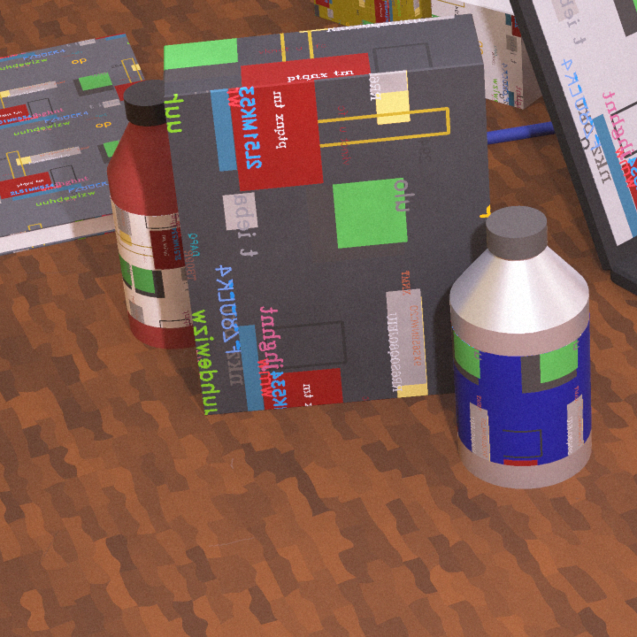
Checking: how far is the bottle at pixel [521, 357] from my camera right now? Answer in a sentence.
The bottle at pixel [521, 357] sits about 118.4cm away.
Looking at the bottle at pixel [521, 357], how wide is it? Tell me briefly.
Looks like 6.9cm.
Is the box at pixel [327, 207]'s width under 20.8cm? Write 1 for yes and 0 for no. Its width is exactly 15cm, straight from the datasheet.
1
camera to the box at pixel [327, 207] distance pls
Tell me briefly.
Depth: 114.8cm.
